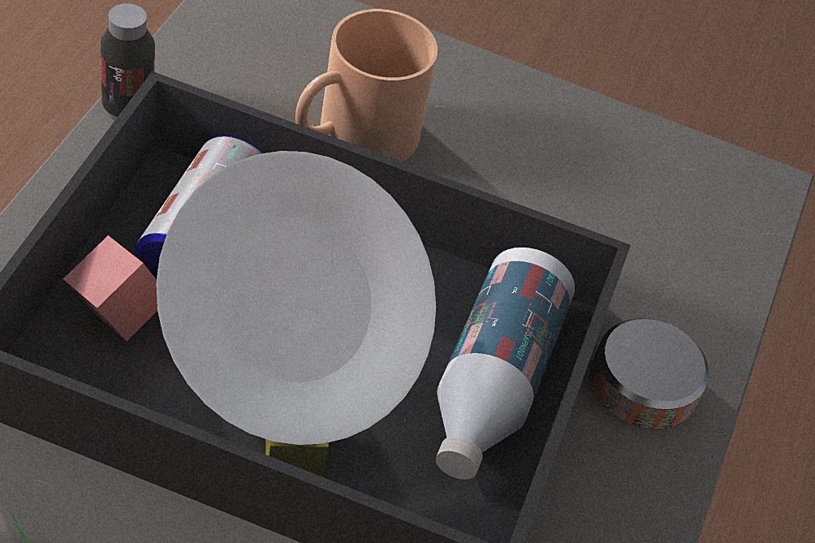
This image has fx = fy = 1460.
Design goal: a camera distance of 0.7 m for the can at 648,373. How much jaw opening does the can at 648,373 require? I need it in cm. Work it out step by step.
Depth: about 108.4 cm
Opposite edges: (598, 348), (699, 399)
Span in pixels = sqrt((699 - 598)^2 + (399 - 348)^2) = 113 px
Physical span = depth * span in pixels / focal length = 108.4 * 113 / 1460 = 8.4 cm
